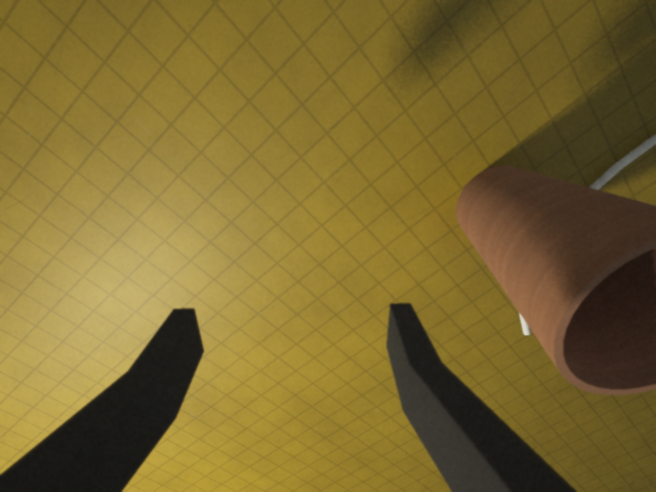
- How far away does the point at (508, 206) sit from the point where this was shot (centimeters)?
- 15.3cm
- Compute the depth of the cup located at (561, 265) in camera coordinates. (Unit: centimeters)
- 11.2cm
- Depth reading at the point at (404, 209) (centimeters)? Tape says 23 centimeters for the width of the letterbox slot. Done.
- 20.5cm
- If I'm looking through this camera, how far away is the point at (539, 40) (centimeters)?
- 16.8cm
